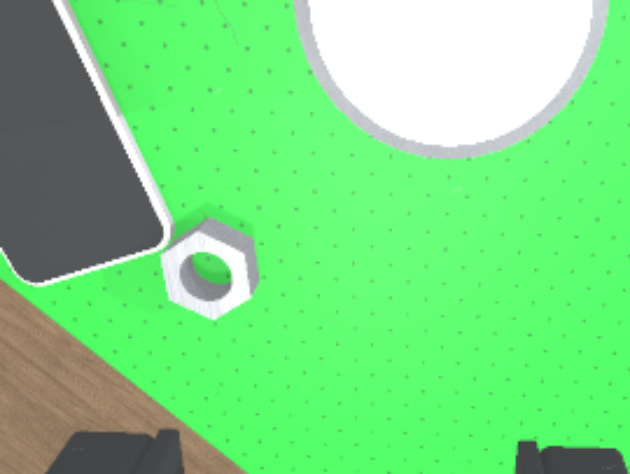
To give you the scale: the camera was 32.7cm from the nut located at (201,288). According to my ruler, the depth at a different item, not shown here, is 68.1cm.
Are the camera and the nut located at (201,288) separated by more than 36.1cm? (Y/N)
N

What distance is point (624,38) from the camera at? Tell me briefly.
Seen from the camera, point (624,38) lies at a depth of 27.7cm.

